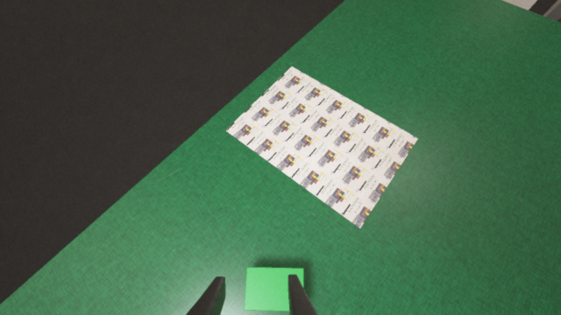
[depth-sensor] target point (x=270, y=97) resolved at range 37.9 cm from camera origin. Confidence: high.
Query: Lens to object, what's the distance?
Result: 37.9 cm
